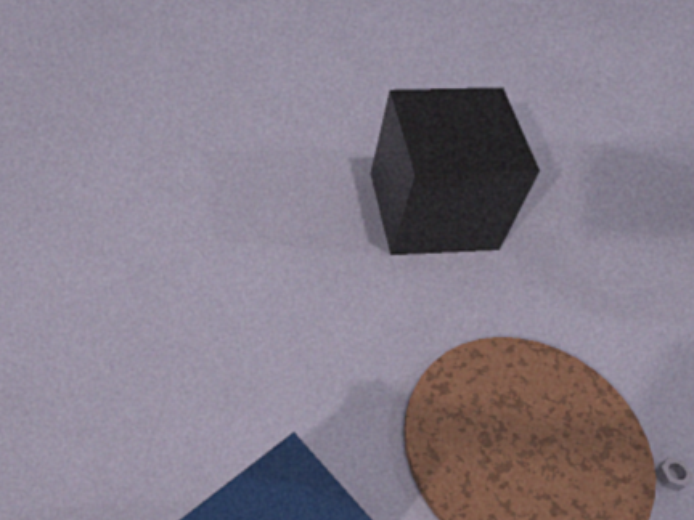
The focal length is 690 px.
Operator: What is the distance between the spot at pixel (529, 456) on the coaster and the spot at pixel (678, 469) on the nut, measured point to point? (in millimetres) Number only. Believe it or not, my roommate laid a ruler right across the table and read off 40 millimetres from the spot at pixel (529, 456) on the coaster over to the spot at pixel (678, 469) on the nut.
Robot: 40
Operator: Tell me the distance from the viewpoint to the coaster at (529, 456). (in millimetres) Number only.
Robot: 185
